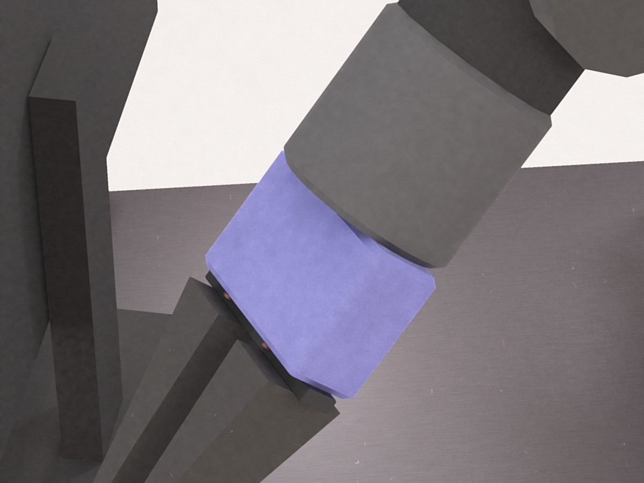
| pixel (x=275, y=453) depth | 78 cm |
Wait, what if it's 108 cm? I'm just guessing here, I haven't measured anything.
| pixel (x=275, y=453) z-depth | 78 cm |
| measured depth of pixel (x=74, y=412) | 128 cm |
